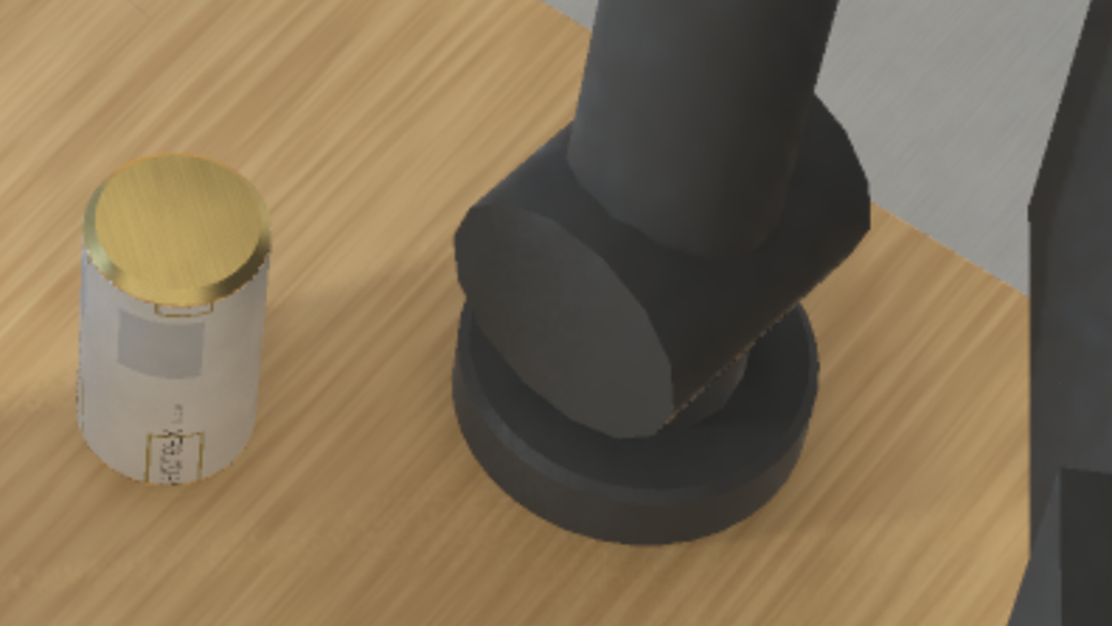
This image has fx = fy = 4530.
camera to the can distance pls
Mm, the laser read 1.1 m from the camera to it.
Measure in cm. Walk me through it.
Depth ≈ 110.0 cm (your figure)
Answer: 110.0 cm
